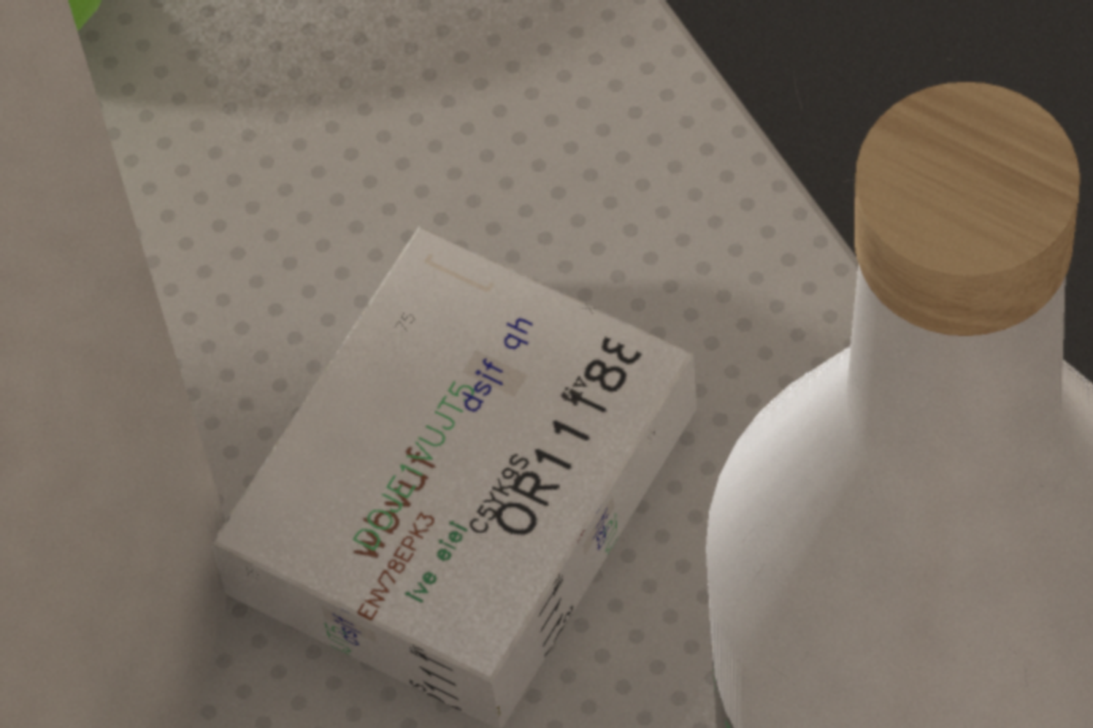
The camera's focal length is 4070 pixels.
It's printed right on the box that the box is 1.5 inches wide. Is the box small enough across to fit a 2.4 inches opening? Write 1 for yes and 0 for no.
1

